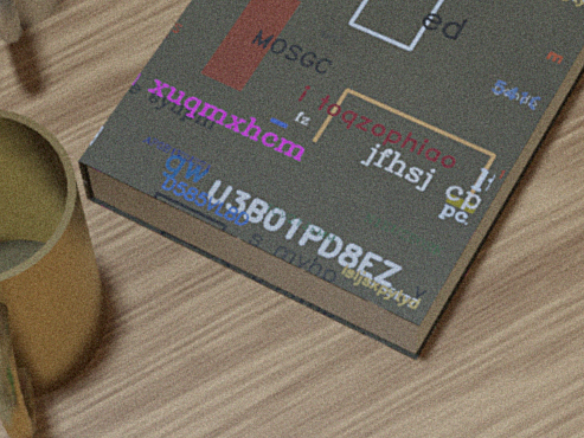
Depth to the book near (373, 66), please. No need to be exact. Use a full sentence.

The distance from the camera to the book near (373, 66) is 0.75 m.

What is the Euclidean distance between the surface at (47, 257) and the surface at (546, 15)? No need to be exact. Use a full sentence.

As the crow flies, the surface at (47, 257) to the surface at (546, 15) is 0.25 m.

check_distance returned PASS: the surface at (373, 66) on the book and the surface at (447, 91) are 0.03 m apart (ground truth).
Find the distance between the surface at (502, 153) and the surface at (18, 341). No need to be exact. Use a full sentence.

The vector from the surface at (502, 153) to the surface at (18, 341) has a length of 0.19 m.

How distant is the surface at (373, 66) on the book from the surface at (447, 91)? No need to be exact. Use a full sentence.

The Euclidean distance from the surface at (373, 66) on the book to the surface at (447, 91) measures 0.03 m.

